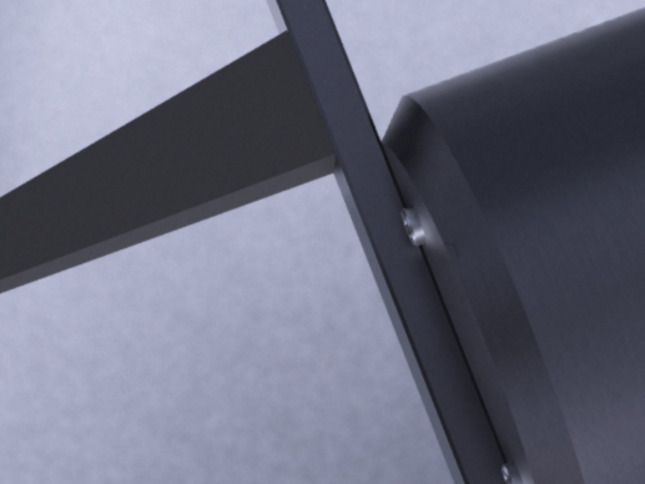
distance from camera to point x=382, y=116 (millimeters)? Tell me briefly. Point x=382, y=116 is at a depth of 438 mm.
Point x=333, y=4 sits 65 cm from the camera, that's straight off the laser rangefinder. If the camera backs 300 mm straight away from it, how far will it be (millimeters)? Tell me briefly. It works out to 950 mm.
